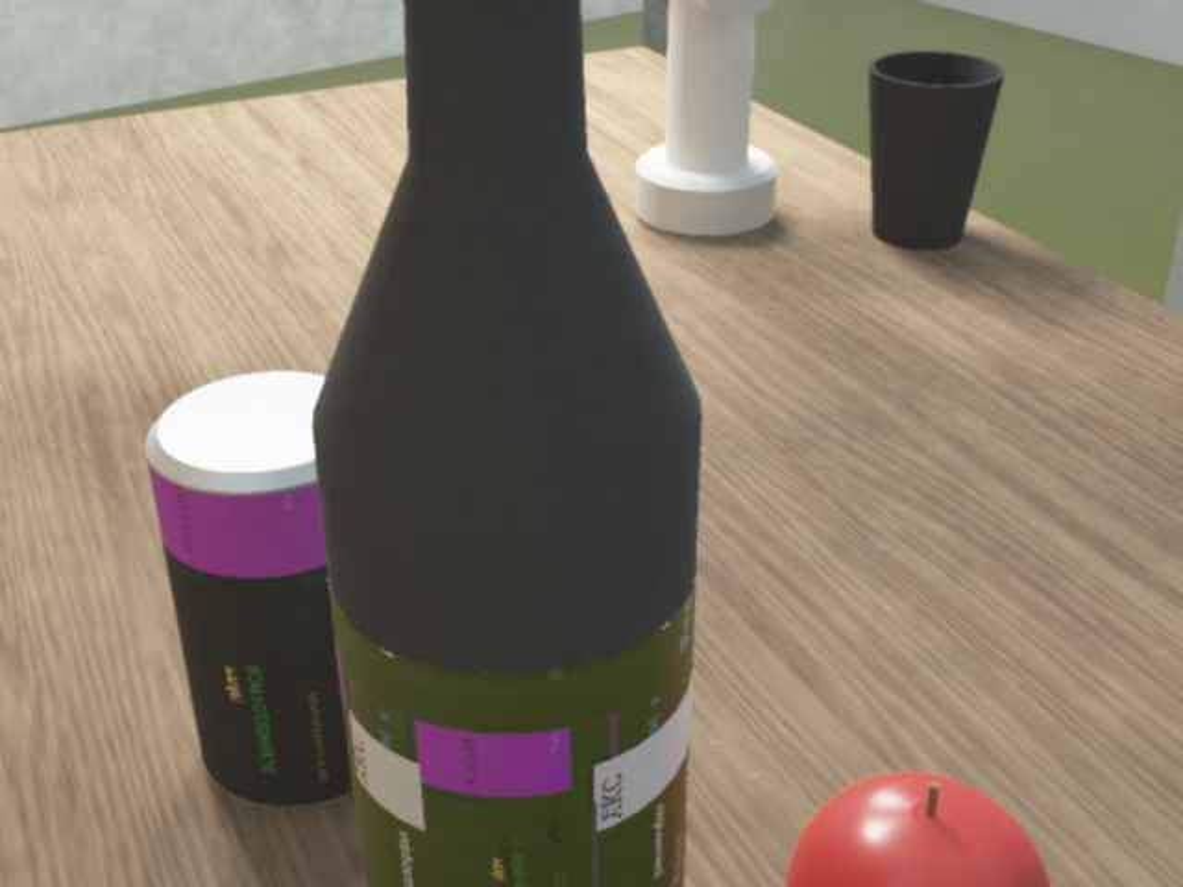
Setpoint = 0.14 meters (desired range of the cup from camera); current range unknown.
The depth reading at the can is 0.398 meters.
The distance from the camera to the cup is 0.791 meters.
